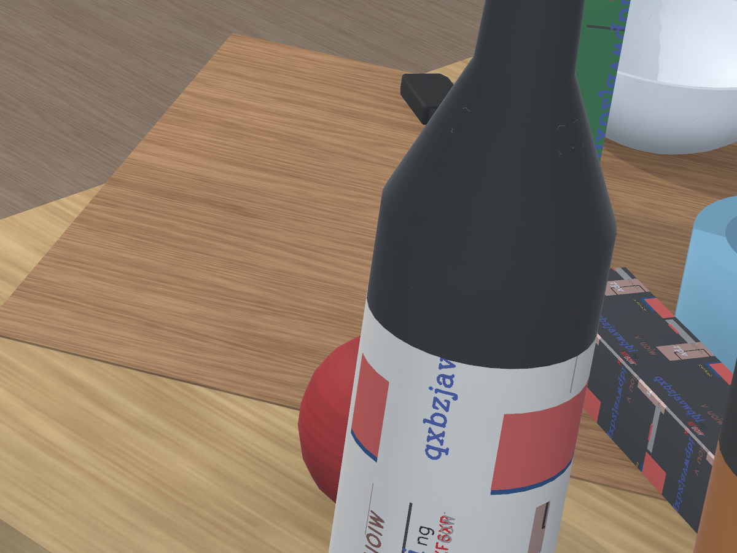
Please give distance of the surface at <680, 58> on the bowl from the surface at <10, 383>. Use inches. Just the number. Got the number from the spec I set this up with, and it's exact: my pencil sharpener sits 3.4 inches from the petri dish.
19.3
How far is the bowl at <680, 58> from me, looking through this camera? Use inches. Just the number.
56.8
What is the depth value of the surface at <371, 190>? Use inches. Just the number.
51.1
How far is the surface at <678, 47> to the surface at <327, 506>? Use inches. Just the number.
19
